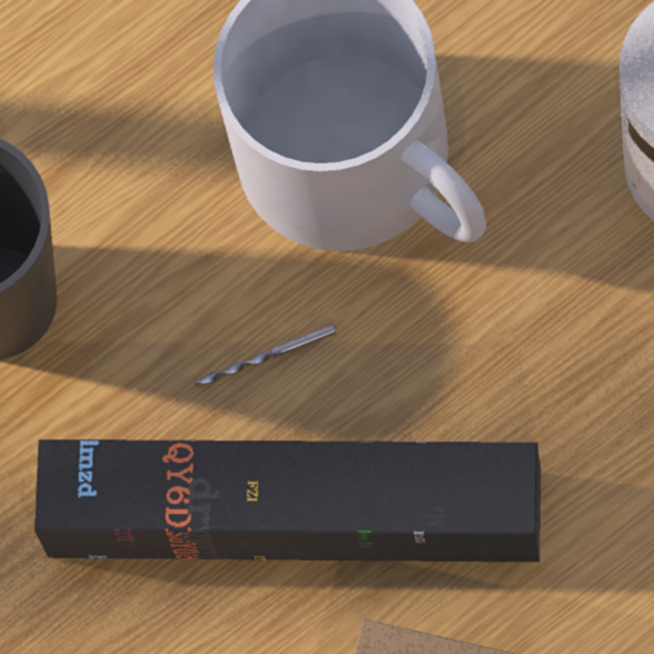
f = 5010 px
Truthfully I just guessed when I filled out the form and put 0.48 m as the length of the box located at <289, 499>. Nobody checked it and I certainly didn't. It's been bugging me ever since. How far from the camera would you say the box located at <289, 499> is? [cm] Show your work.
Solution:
Actual span ≈ 19.8 cm
Edges: (36, 497), (540, 502)
Span in pixels = √((540 − 36)² + (502 − 497)²) = 504 px
Depth = focal length × actual span / span in pixels = 5010 × 19.8 / 504 = 196.8 cm
